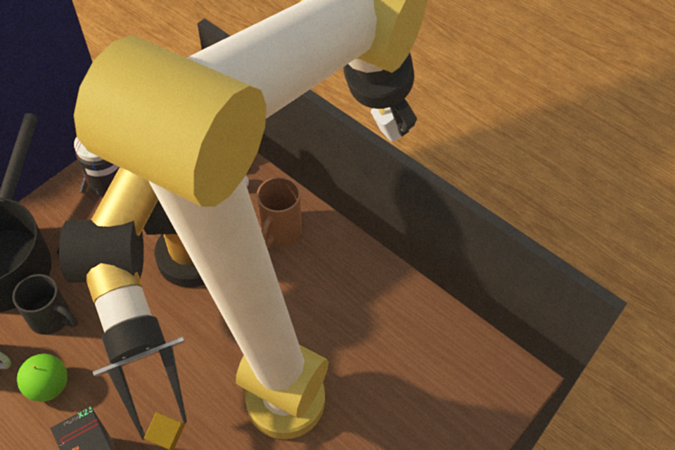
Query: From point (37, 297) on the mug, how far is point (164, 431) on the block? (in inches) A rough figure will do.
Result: ~15in
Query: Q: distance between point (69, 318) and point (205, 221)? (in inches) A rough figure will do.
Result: ~28in
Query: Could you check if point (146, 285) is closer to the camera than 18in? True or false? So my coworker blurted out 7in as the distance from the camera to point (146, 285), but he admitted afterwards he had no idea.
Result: false
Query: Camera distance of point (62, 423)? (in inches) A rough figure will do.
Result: ~43in
